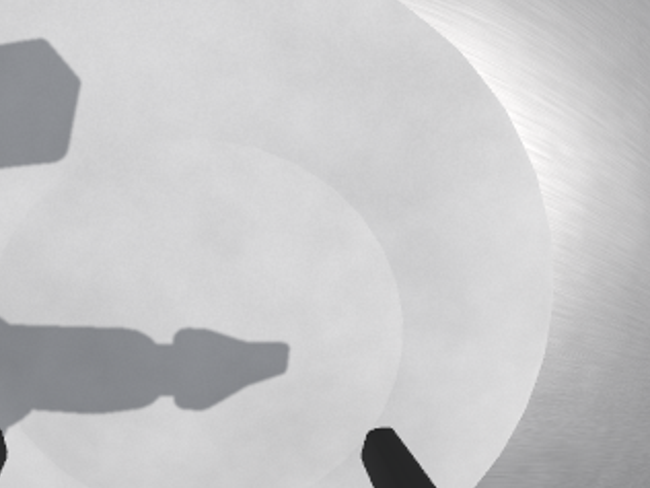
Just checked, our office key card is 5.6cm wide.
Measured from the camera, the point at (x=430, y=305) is 14.7cm away.
